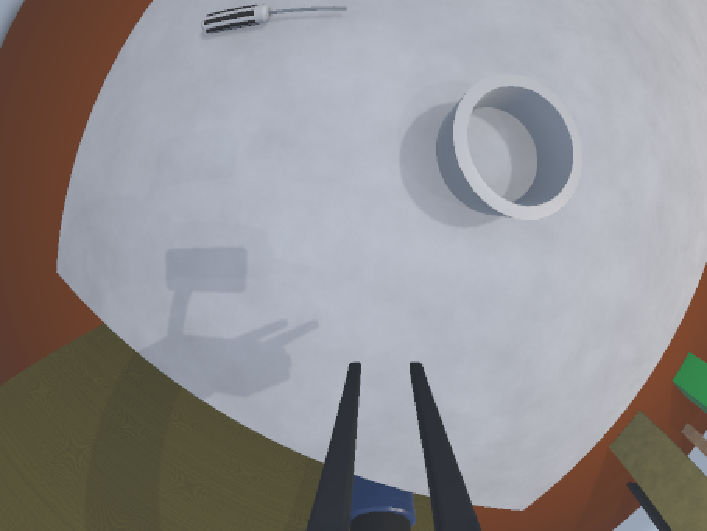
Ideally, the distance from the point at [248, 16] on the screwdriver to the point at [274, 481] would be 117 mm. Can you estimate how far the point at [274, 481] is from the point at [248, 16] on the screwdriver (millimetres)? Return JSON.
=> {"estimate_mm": 554}
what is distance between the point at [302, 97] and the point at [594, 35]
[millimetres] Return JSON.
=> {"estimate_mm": 291}
